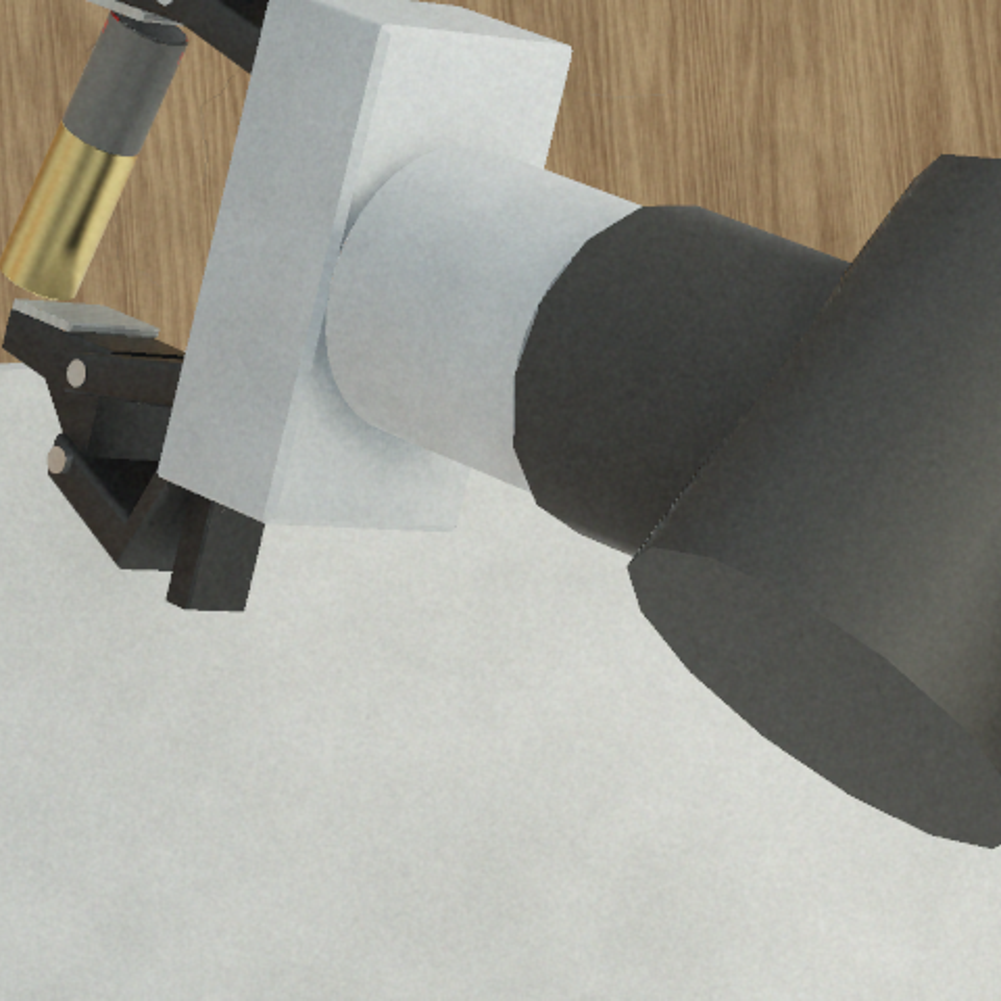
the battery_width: 1.4 cm.
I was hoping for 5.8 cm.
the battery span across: 1.4 cm.
